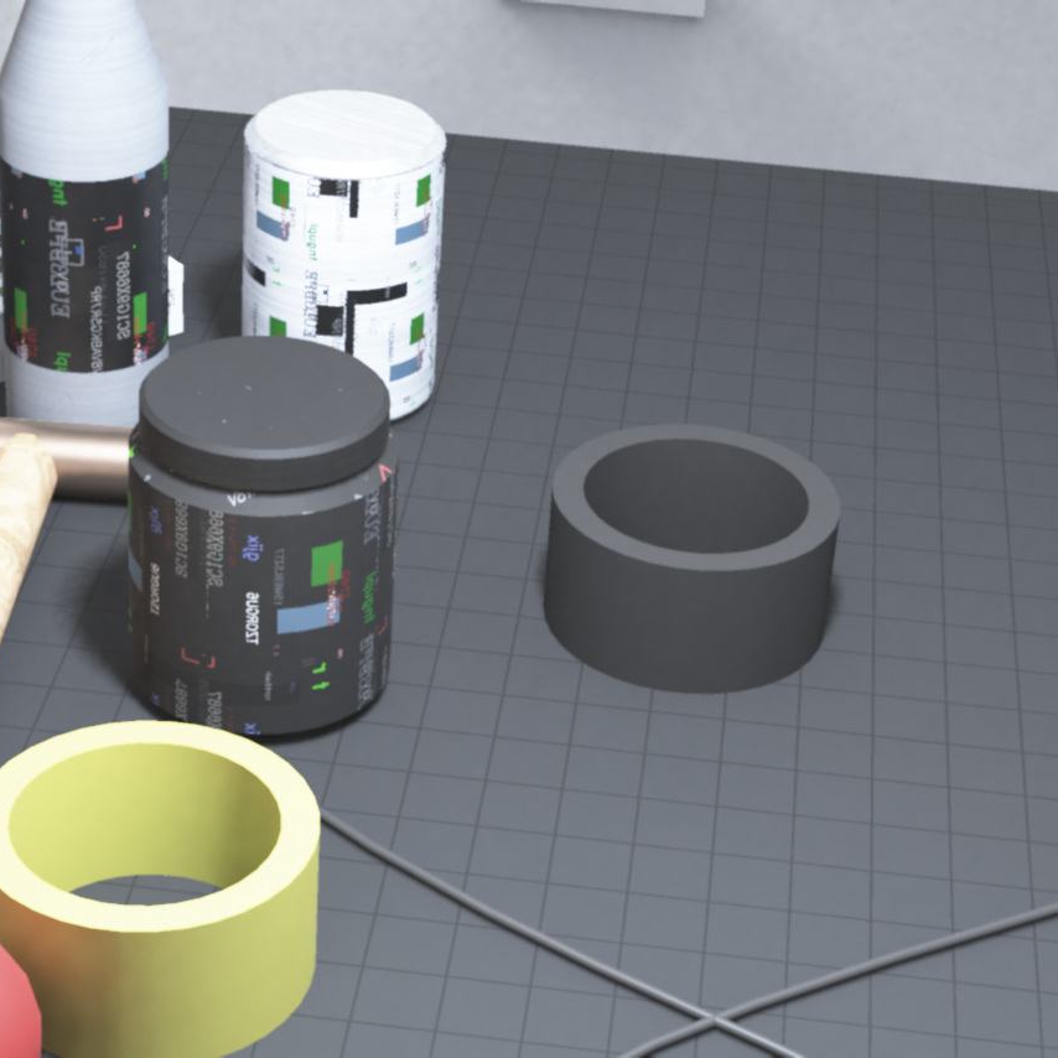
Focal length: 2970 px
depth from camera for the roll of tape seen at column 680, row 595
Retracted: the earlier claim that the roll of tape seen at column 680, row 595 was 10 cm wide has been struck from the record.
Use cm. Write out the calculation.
Physical size ≈ 9.5 cm
Opposite edges: (547, 544), (832, 573)
Size in pixels = √((832 - 547)² + (573 - 544)²) = 286 px
Distance from the camera = focal length · physical size / size in pixels = 2970 · 9.5 / 286 = 98.7 cm
